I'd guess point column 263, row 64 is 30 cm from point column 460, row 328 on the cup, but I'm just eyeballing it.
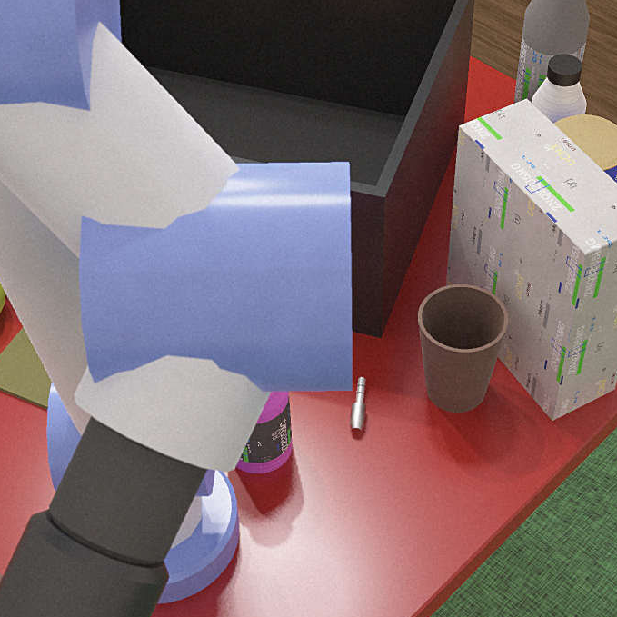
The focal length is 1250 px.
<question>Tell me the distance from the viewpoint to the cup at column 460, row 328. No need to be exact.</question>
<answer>104 cm.</answer>
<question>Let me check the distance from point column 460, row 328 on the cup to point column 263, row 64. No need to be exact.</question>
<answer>41 cm.</answer>
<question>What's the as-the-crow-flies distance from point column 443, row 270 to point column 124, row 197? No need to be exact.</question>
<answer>70 cm.</answer>
